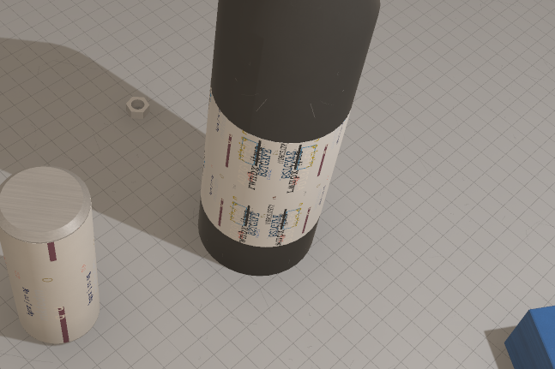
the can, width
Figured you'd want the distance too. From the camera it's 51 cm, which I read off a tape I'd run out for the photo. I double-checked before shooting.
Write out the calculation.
Depth ≈ 51.0 cm (given)
Edges: (6, 265), (94, 243)
Size in pixels = √((94 - 6)² + (265 - 243)²) = 91 px
Focal length ≈ 880 px
True size = depth · size in pixels / focal length = 51.0 · 91 / 880 = 5.3 cm
